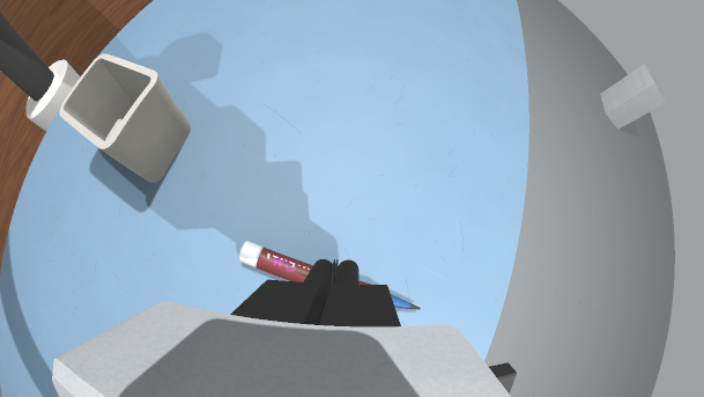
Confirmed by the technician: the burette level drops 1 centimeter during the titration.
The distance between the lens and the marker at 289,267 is 15.8 centimeters.
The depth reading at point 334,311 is 7.5 centimeters.
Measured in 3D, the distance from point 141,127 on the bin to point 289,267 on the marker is 13.4 centimeters.
